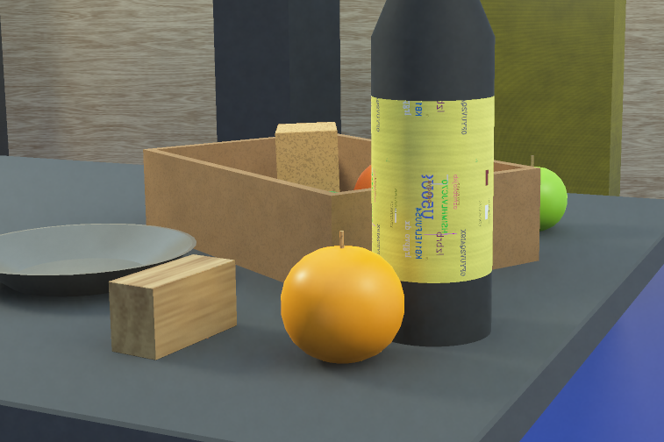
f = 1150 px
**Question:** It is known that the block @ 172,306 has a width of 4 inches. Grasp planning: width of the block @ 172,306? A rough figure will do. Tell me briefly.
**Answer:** 4 inches wide.

